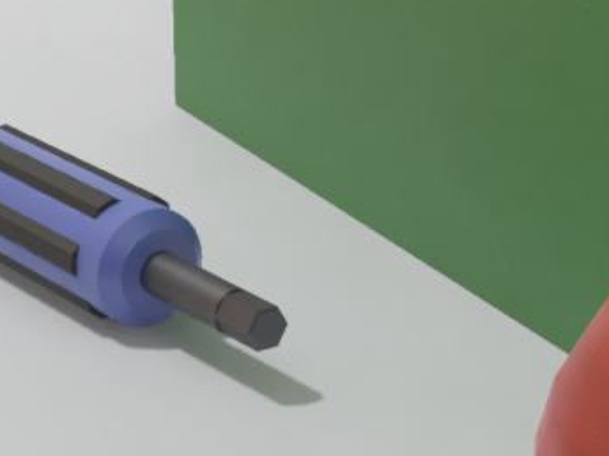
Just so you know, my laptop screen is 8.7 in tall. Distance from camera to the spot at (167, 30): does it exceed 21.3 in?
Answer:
yes
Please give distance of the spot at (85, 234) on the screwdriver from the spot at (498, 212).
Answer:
Close to 2.9 in.
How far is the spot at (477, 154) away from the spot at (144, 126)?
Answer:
It comes to 5.1 in.
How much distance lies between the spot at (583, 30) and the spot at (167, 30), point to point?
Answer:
~9.6 in
